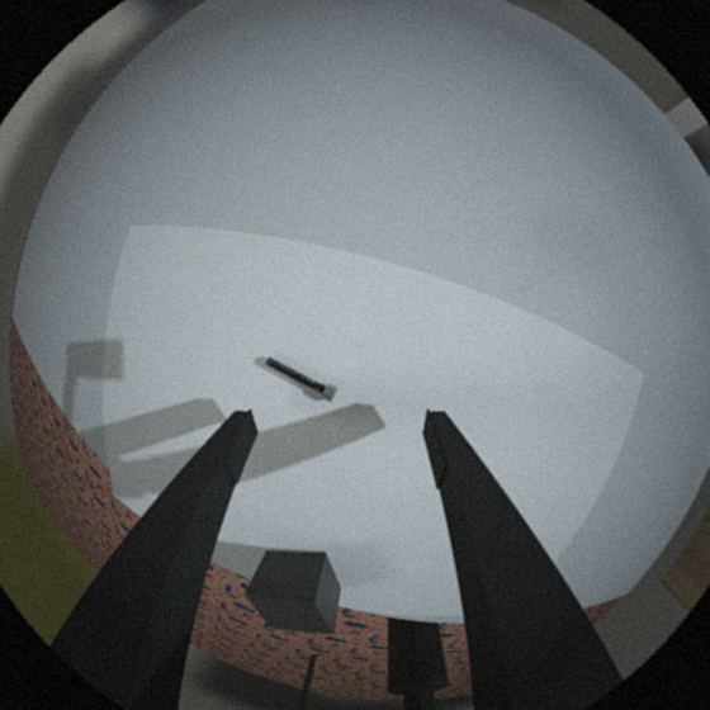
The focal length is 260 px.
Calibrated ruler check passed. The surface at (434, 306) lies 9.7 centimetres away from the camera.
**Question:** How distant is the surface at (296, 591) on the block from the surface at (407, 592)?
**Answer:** Around 7.4 centimetres

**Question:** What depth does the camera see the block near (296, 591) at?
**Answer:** Around 8.2 centimetres

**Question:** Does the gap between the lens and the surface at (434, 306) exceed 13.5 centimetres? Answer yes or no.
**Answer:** No

